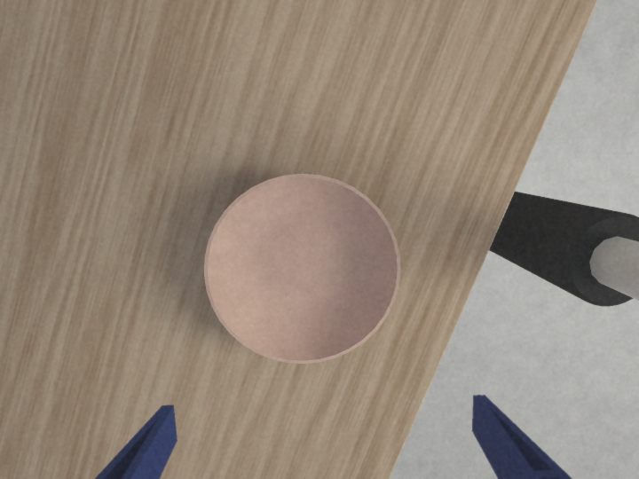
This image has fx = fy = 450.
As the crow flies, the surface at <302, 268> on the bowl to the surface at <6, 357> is 0.293 m.
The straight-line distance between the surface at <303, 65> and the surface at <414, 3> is 0.107 m.
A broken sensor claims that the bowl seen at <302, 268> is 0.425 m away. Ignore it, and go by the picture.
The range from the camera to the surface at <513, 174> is 0.418 m.
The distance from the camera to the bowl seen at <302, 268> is 0.422 m.
